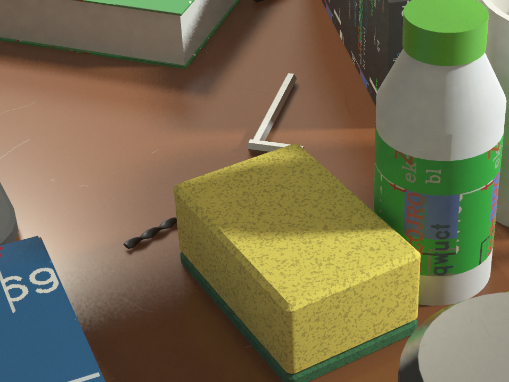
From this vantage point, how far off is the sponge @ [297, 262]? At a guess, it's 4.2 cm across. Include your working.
Physical span ~ 6.7 cm
Edge pixels: (227, 316), (362, 201)
Span in the image = sqrt((362 - 227)**2 + (316 - 201)**2) = 177 px
Focal length ~ 1220 px
Depth = focal length * physical span / span in the image = 1220 * 6.7 / 177 = 46.2 cm
